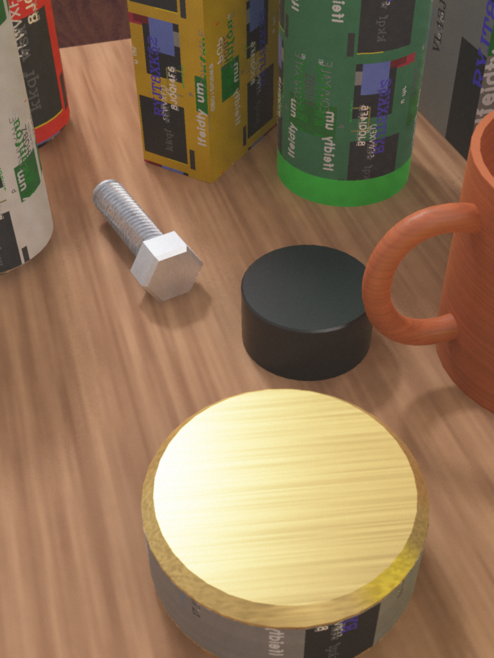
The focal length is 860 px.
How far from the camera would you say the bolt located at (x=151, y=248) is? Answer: Somewhere near 35.3 centimeters.
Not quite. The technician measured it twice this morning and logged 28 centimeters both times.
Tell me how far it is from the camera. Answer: The camera is 28 centimeters from the bolt located at (x=151, y=248).
